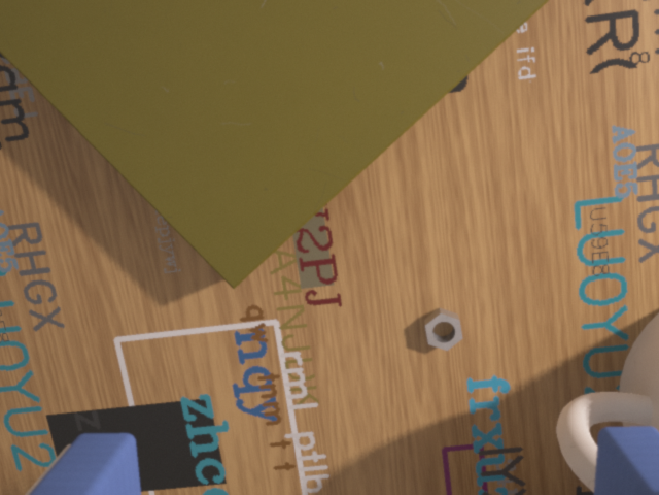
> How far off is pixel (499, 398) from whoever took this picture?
The camera sees pixel (499, 398) at a depth of 247mm.
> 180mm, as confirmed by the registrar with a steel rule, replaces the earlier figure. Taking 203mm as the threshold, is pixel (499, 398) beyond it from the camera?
no
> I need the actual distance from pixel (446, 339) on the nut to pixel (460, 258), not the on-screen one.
The direct distance between pixel (446, 339) on the nut and pixel (460, 258) works out to 23mm.
